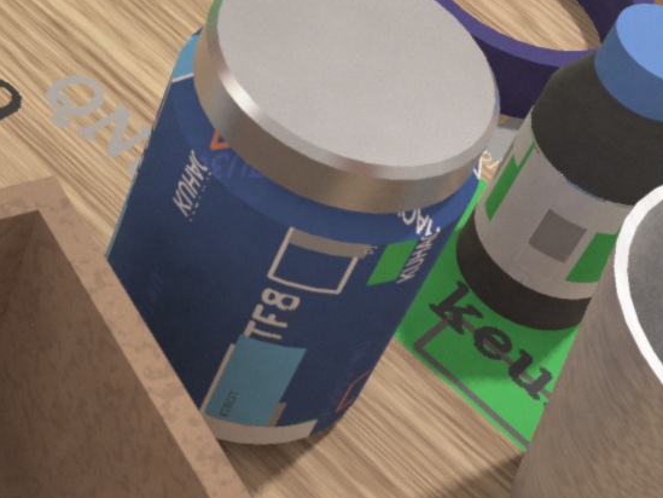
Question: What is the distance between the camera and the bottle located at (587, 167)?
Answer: 451 mm

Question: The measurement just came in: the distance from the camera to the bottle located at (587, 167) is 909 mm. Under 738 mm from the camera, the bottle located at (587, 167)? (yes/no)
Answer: No

